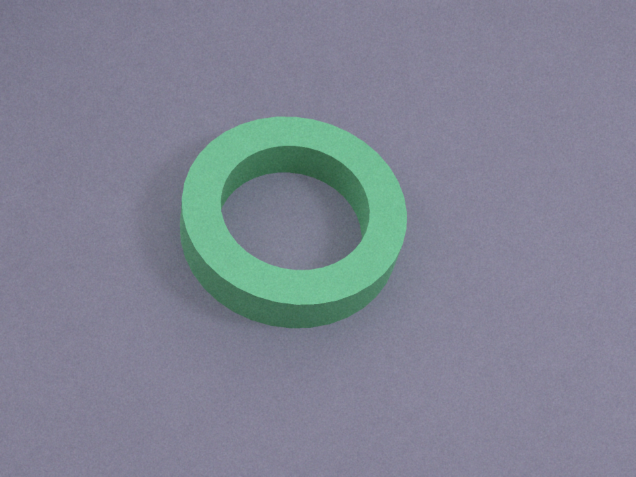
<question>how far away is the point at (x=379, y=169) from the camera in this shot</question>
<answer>Around 0.613 m</answer>
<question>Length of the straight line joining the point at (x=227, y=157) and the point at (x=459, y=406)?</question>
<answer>Around 0.172 m</answer>
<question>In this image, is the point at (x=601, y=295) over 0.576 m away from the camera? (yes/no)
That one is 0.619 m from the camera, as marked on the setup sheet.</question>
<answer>Yes</answer>
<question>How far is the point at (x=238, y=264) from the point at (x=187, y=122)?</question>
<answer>Around 0.11 m</answer>
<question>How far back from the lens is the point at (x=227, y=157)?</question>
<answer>Around 0.604 m</answer>
